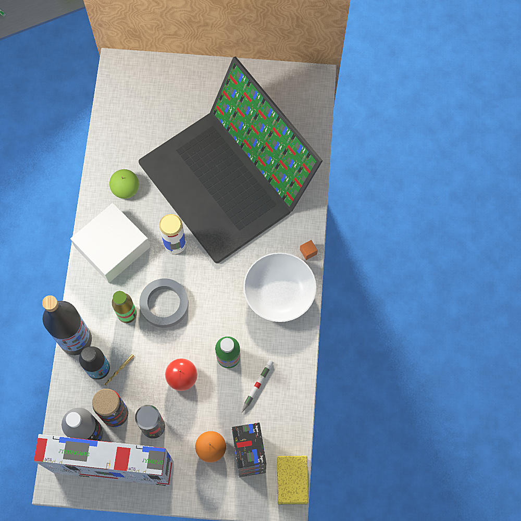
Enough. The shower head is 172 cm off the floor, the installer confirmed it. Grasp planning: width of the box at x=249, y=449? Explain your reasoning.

Distance from the camera ≈ 203.1 cm
Edge pixels: (235, 452), (263, 447)
Size in pixels = √((263 - 235)² + (452 - 447)²) = 28 px
Focal length ≈ 980 px
Actual size = distance from the camera · size in pixels / focal length = 203.1 · 28 / 980 = 5.8 cm
